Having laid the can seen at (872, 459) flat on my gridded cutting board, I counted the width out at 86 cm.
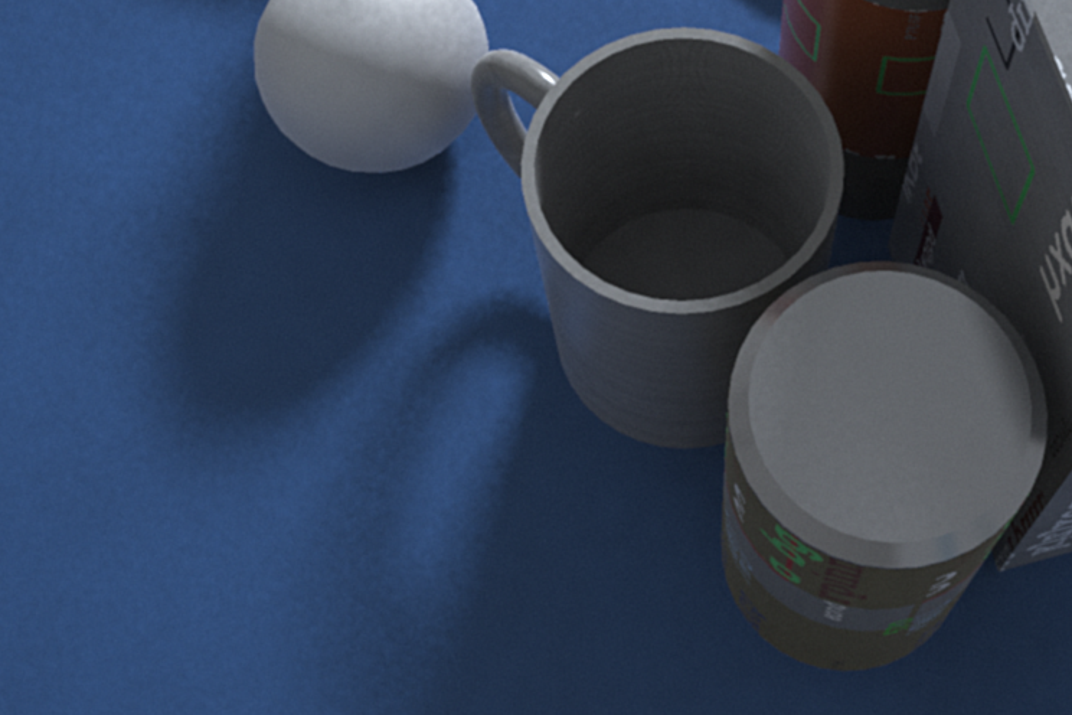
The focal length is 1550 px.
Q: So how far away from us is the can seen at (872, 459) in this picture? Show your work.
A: 86 cm can't be right, so I'll go by the picture.
Physical size ≈ 6.2 cm
Opposite edges: (733, 375), (992, 547)
Apparent size = √((992 - 733)² + (547 - 375)²) = 311 px
Depth = focal length · physical size / apparent size = 1550 · 6.2 / 311 = 30.9 cm
